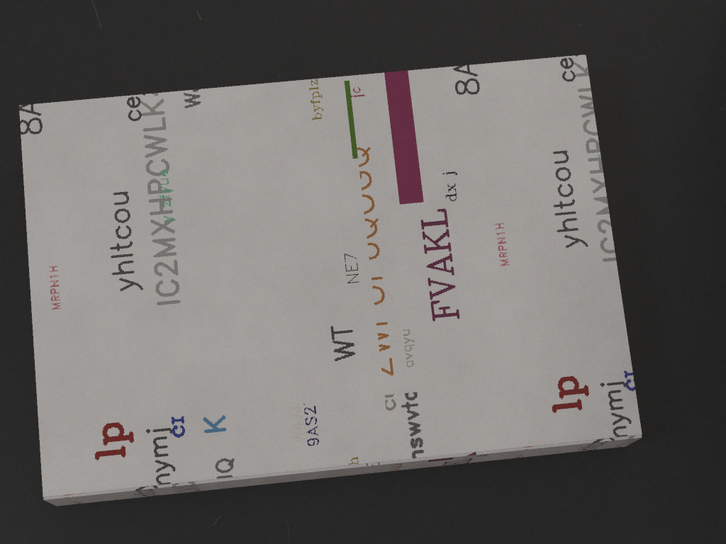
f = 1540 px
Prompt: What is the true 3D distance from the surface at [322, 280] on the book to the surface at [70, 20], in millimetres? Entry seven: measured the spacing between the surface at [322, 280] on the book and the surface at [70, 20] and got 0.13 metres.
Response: 130mm

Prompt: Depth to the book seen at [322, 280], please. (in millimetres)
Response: Roughly 477mm

